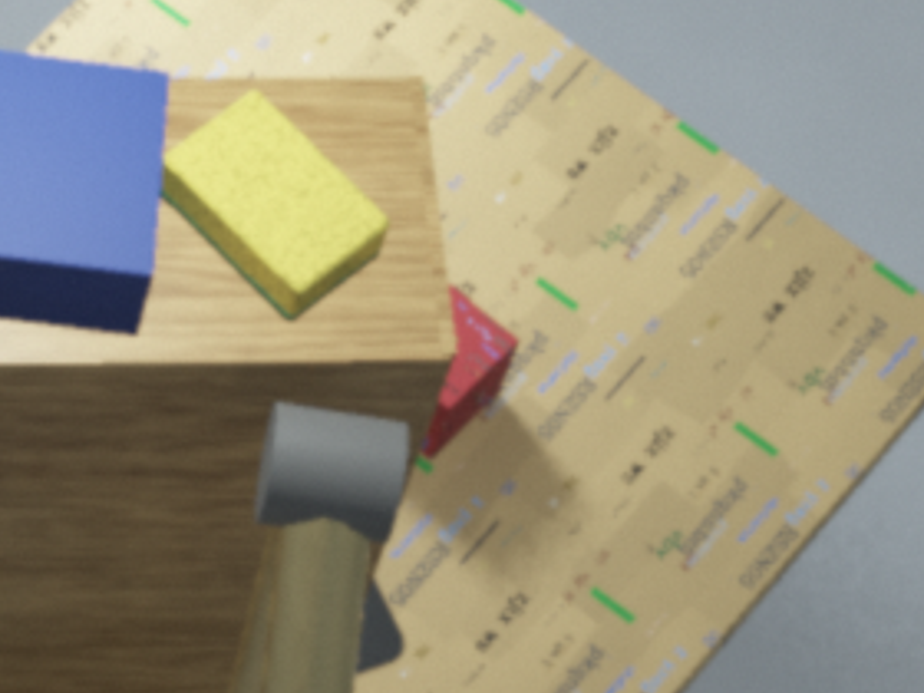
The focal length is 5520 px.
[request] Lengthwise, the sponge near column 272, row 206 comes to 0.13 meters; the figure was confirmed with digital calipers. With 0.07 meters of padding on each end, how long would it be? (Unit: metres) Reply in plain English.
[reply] That would be 0.27 meters.
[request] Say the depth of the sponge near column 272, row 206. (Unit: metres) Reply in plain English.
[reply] Measured from the camera, the sponge near column 272, row 206 is 3.4 meters away.
